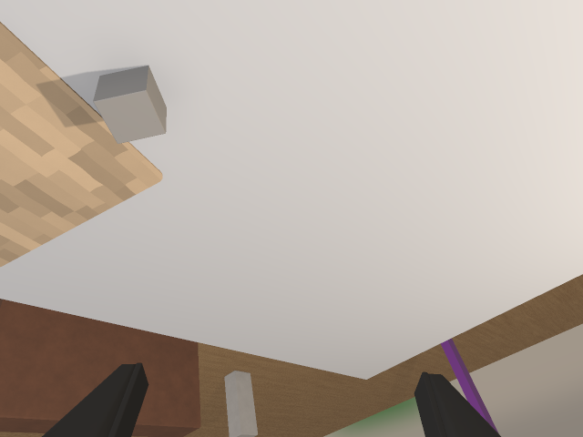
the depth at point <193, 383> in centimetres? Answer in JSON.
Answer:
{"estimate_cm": 160}
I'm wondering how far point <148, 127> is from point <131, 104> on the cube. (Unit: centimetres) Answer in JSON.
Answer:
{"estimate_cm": 2.1}
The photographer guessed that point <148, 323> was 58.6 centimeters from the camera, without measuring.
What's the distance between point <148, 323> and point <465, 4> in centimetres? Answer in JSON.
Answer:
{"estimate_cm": 52.6}
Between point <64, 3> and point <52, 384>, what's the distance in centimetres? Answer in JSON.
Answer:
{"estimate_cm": 132.3}
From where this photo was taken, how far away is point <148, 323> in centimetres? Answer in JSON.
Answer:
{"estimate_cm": 55.3}
